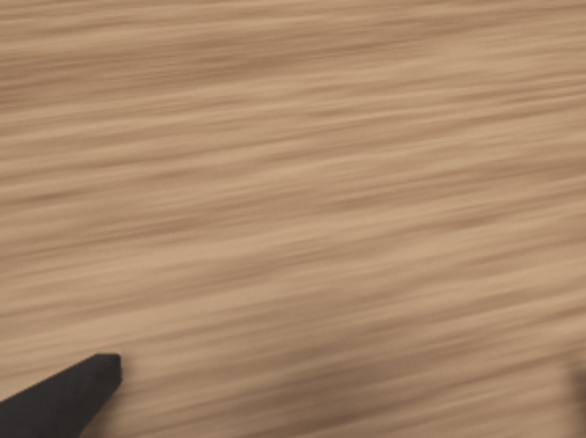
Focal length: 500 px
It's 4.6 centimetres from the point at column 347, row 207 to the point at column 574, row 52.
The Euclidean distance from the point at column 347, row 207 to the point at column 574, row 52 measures 4.6 centimetres.
